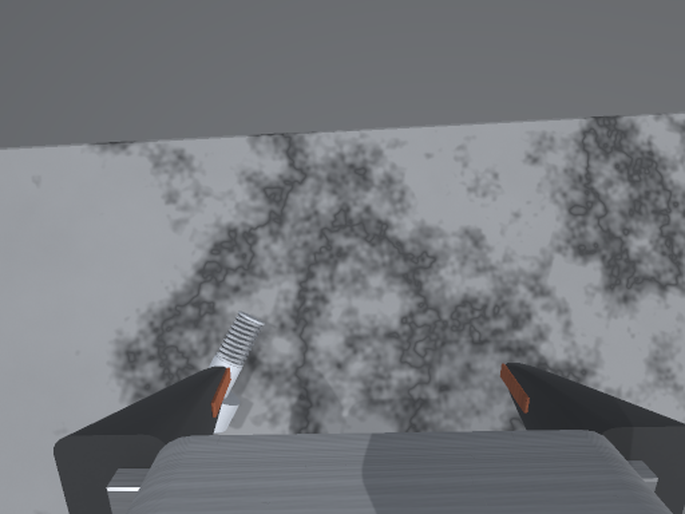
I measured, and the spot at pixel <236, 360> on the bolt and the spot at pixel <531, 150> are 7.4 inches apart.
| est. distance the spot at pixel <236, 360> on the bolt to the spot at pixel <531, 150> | 7.4 inches. |
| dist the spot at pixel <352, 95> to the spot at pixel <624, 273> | 33.9 inches. |
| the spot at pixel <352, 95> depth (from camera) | 38.6 inches. |
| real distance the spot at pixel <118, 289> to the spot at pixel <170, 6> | 39.9 inches. |
